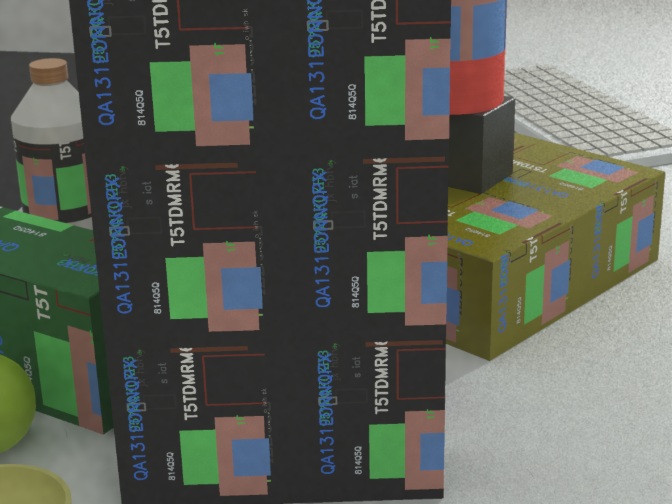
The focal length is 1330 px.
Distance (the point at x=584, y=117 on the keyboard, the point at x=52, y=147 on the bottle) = 54 centimeters
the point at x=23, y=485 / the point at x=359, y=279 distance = 23.2 centimeters
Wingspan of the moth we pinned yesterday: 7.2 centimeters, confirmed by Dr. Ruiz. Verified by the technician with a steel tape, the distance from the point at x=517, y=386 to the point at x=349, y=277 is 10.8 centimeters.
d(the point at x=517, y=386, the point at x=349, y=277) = 10.8 centimeters
